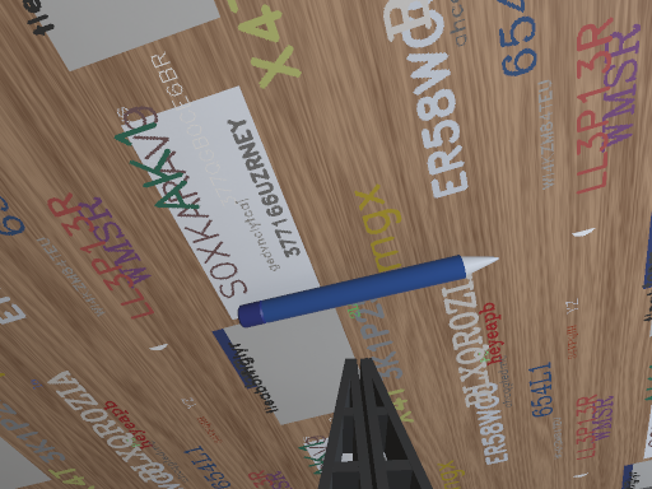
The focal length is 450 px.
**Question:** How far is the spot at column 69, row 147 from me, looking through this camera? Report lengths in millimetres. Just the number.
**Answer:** 163

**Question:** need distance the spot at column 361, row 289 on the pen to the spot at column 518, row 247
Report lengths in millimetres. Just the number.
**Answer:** 72

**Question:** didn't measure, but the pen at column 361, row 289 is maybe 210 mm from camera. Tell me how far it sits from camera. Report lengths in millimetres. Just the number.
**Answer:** 194

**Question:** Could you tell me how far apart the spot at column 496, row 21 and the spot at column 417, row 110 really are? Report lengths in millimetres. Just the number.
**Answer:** 37

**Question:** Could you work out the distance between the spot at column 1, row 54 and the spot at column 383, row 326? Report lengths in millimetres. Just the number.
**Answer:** 182

